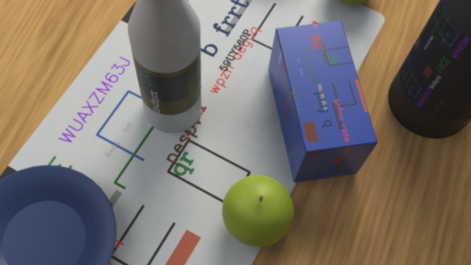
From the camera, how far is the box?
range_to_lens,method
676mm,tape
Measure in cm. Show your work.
Distance from the camera = 67.6 cm (your figure)
So the depth is 67.6 cm.
